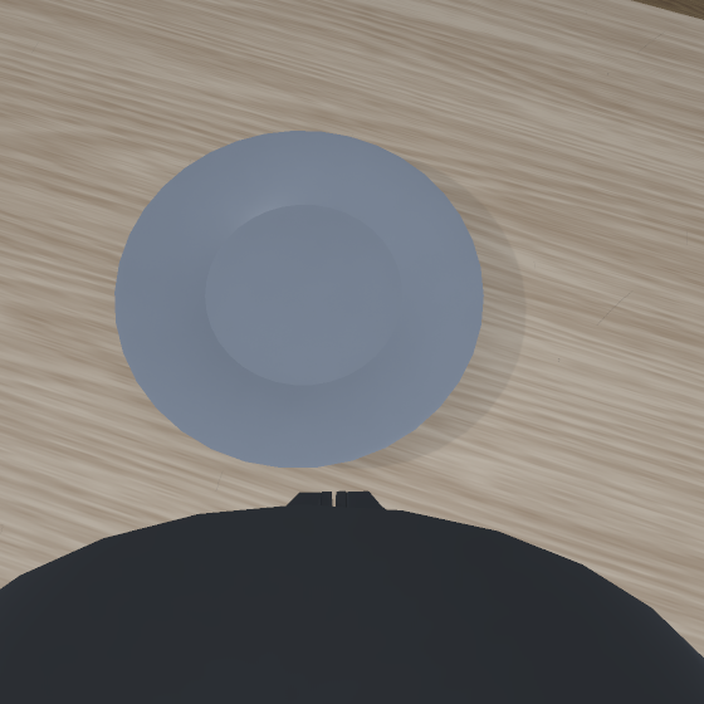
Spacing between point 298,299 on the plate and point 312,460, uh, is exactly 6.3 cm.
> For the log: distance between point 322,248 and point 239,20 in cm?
I get 13.5 cm.
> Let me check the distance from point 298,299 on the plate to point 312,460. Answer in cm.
It's 6.3 cm.
